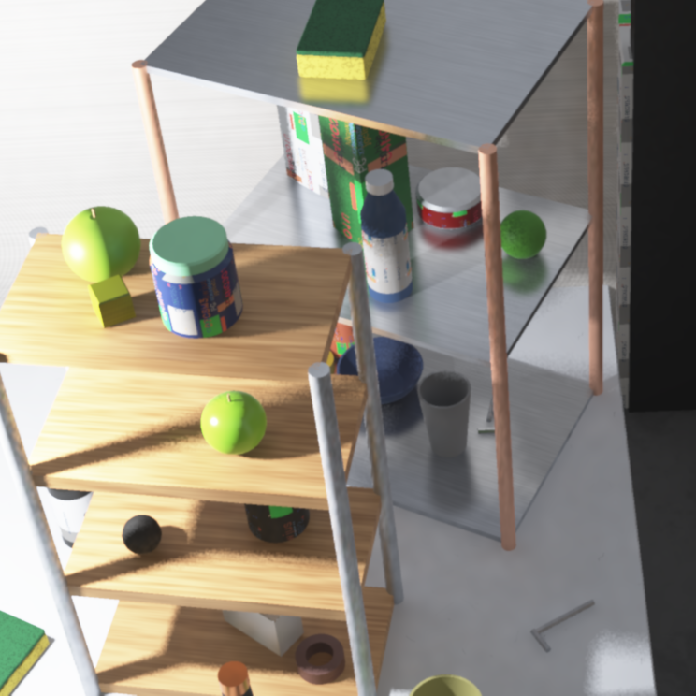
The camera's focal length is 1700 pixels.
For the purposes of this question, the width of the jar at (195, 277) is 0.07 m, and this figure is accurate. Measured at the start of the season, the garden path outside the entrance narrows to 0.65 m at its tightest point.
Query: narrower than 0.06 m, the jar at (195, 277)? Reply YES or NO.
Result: NO
